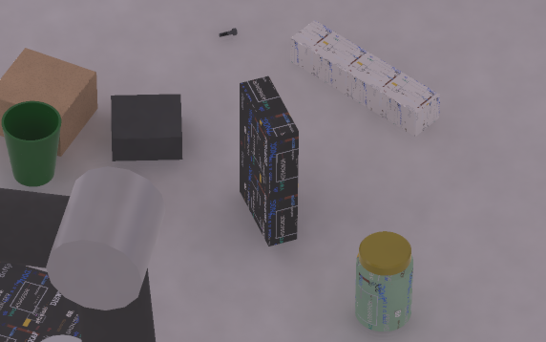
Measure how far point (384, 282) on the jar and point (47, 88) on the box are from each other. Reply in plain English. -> They're about 0.52 m apart.
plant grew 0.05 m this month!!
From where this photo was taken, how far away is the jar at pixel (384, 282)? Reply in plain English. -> 4.52 m, roughly.
